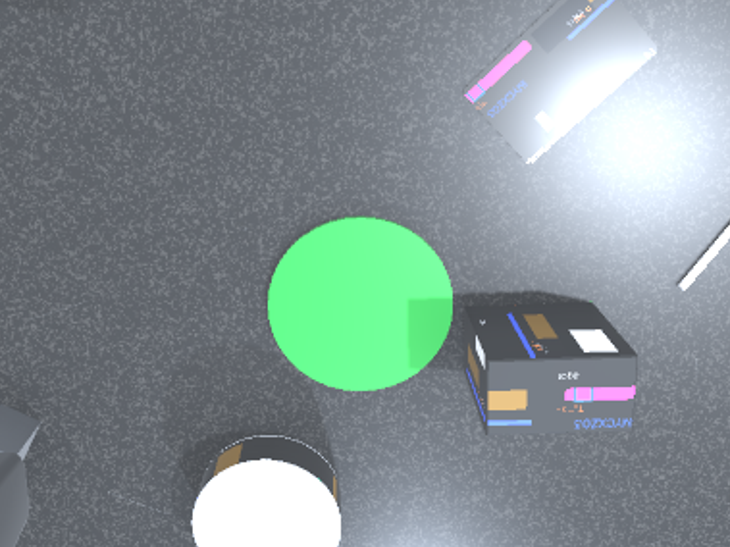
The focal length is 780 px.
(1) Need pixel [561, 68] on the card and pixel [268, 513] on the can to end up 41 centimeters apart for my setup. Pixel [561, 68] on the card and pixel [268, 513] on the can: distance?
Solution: 29 centimeters
